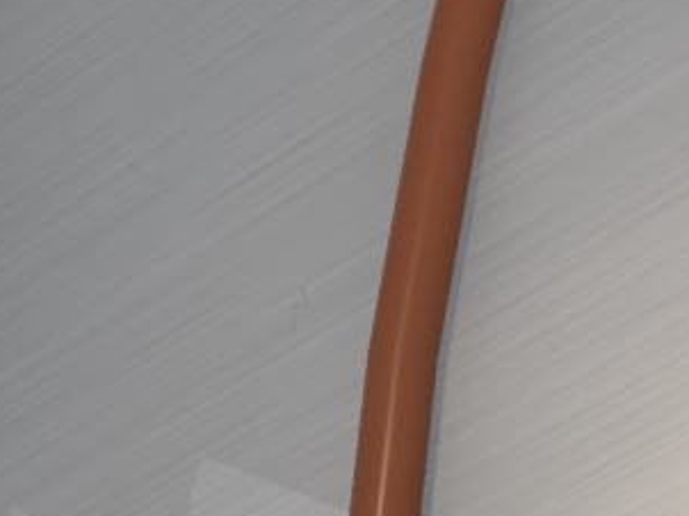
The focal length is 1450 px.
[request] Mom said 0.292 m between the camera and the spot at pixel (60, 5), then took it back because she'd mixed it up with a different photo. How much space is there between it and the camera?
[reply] Around 0.143 m
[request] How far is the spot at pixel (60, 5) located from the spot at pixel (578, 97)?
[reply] Around 0.054 m
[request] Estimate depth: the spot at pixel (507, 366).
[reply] Around 0.117 m
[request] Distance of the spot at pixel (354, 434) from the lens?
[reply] Around 0.121 m
